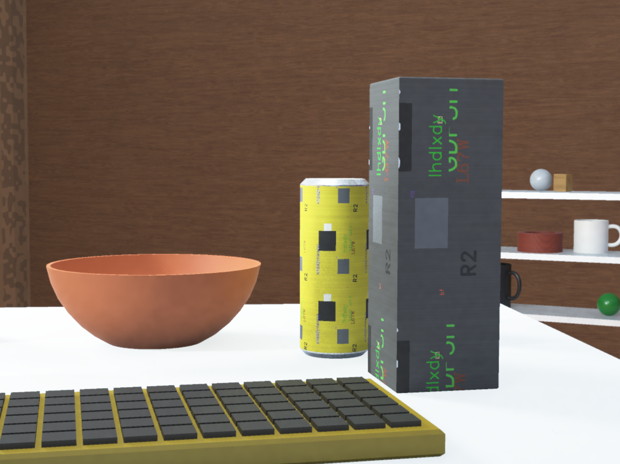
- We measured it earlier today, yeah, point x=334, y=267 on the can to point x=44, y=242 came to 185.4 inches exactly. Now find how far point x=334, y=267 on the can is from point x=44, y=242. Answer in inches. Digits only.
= 185.4
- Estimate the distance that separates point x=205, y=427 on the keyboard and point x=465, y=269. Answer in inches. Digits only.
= 9.1
